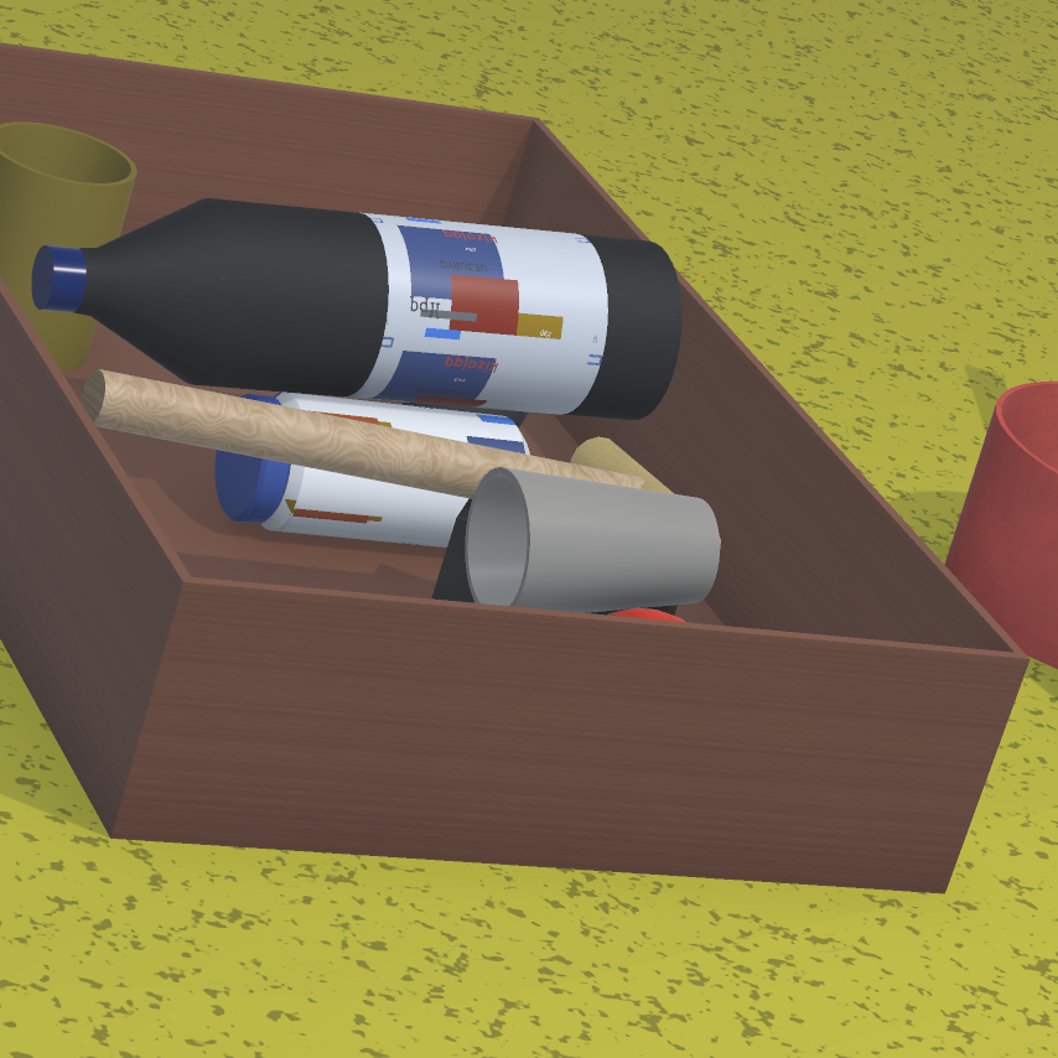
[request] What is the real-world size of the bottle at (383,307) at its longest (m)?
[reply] Approximately 0.32 m.
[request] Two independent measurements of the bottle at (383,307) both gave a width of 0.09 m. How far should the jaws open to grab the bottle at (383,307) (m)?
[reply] 0.09 m.
